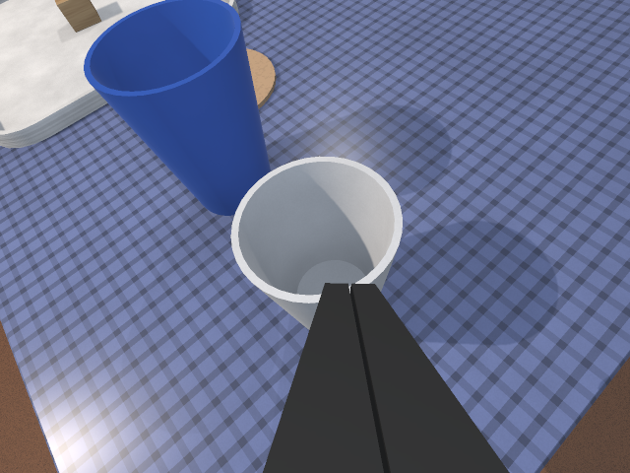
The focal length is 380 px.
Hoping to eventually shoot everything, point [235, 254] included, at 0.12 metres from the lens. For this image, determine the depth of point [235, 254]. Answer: 0.15 metres.
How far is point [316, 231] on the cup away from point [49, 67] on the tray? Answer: 0.36 metres.
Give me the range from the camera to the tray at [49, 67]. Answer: 0.38 metres.
